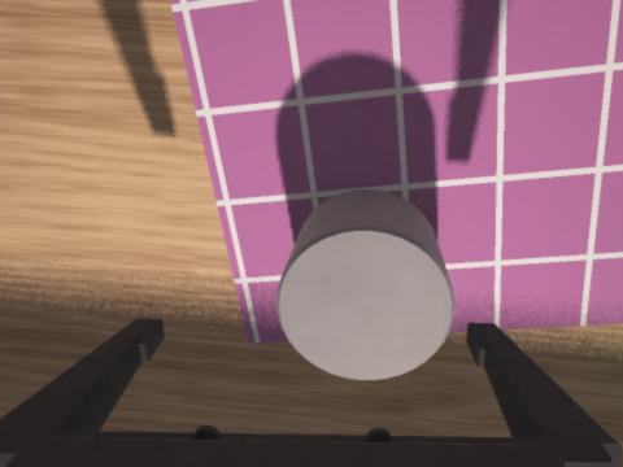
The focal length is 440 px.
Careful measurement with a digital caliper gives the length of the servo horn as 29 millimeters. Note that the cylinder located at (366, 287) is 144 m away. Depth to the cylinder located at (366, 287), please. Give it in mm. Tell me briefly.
That 144 m doesn't fit this picture. I'd estimate 144 millimeters.

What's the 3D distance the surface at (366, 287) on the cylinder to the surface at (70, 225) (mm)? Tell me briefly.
Close to 137 millimeters.

